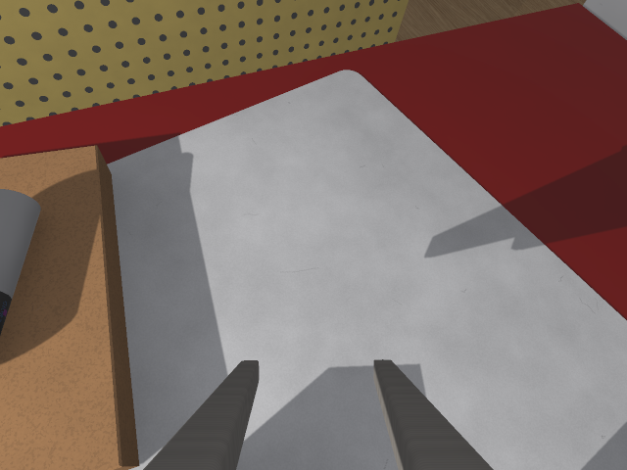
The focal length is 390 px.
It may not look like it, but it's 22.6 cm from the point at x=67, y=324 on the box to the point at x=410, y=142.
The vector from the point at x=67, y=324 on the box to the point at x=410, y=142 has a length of 22.6 cm.
